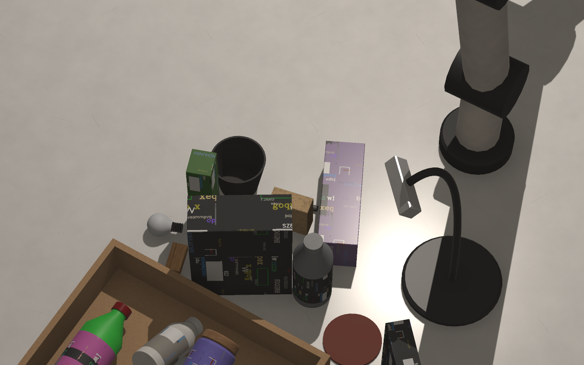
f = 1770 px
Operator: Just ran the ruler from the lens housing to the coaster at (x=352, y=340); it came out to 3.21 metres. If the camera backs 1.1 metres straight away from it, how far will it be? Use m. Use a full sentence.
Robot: It works out to 4.31 metres.
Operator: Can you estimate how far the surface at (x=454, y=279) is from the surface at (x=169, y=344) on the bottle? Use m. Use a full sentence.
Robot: A straight line from the surface at (x=169, y=344) on the bottle to the surface at (x=454, y=279) would be 0.55 metres long.
